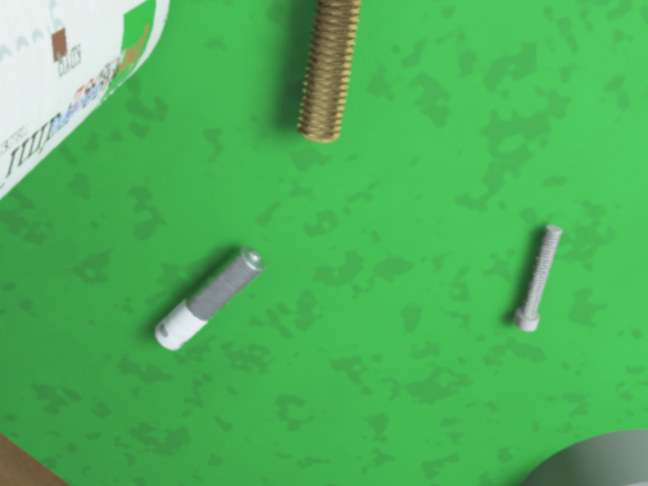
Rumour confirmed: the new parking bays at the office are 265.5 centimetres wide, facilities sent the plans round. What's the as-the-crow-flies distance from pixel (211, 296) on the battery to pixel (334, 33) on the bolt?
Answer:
9 centimetres.
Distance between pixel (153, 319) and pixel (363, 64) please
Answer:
11.1 centimetres.
